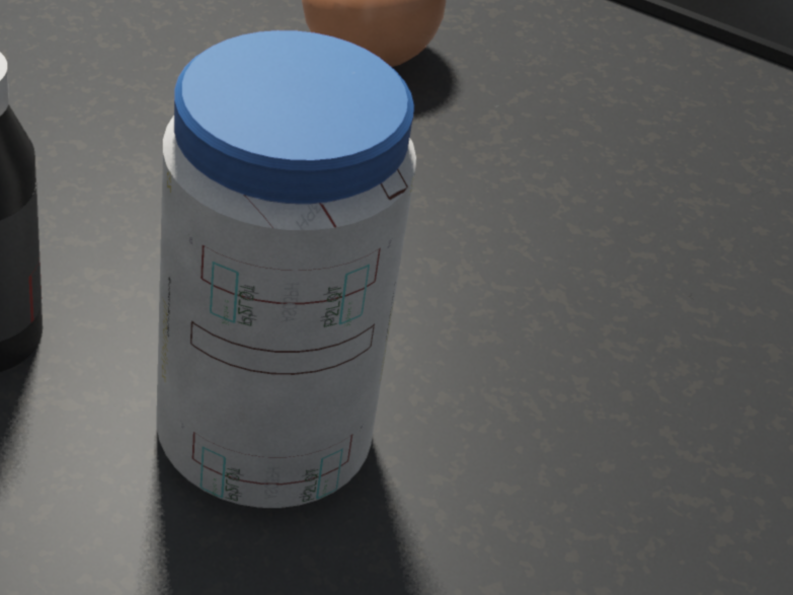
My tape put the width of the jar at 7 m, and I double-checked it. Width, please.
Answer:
It looks closer to 7 centimeters, so I'd double-check that 7 m.
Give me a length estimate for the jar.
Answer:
15.1 centimeters
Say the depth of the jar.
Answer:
38.5 centimeters
